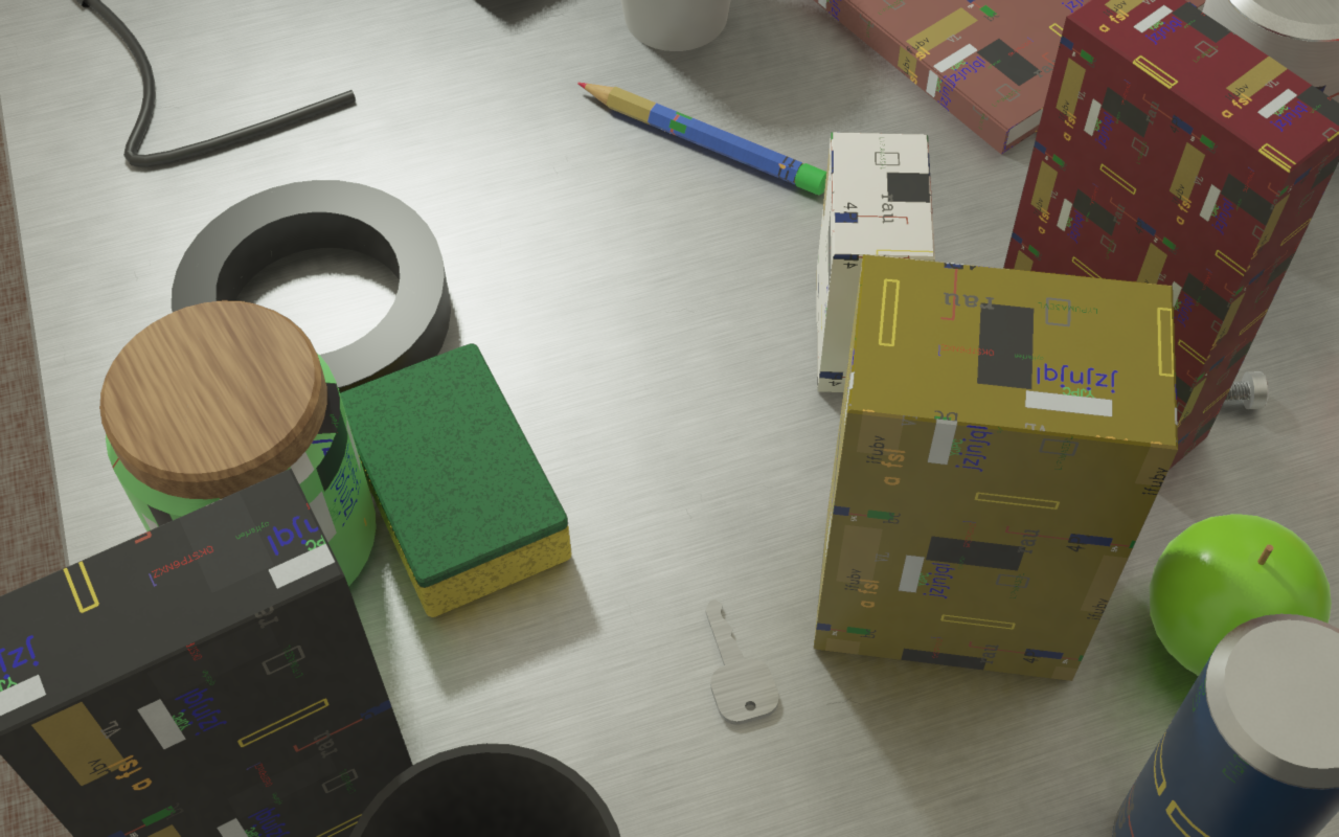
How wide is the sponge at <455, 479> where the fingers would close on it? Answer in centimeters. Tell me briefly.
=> 6.1 centimeters
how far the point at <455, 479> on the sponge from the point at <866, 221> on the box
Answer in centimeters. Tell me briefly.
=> Approximately 18.2 centimeters.
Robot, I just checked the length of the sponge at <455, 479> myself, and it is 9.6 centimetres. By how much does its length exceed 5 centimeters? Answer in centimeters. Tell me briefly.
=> That would be 4.6 centimeters.
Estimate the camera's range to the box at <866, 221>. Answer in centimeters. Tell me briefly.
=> The camera is 62.1 centimeters from the box at <866, 221>.
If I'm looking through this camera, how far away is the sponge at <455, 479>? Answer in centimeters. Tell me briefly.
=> That's 62.9 centimeters.
